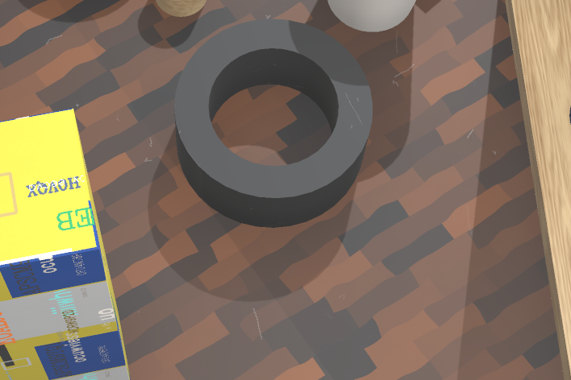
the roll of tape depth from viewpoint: 33 inches
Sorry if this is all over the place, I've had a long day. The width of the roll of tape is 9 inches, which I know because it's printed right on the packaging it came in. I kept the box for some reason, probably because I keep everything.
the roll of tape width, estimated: 9 inches
